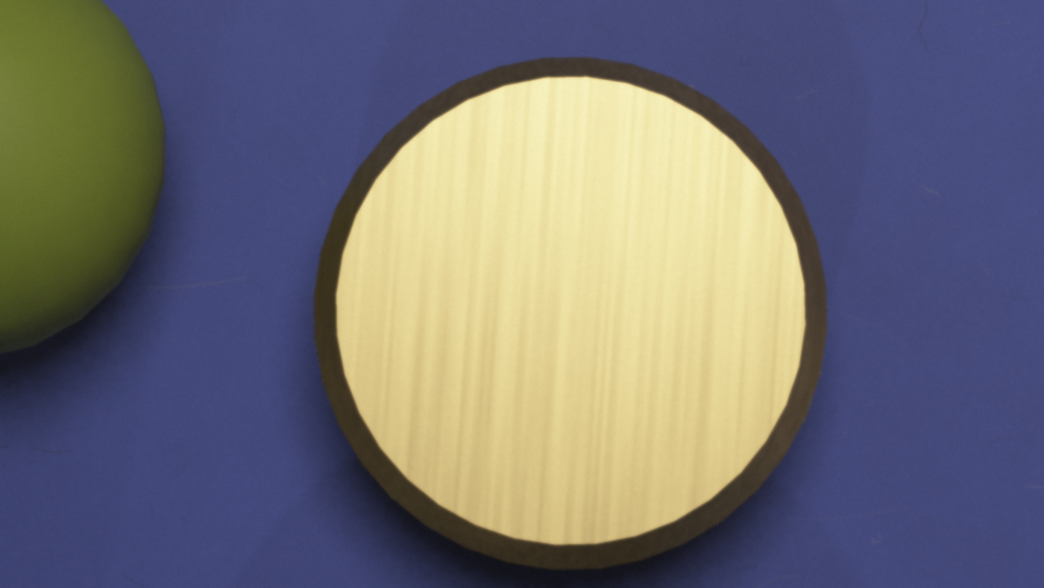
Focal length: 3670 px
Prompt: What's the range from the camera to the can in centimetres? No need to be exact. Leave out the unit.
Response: 60

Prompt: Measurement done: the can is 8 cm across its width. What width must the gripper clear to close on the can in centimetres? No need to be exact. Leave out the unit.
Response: 8

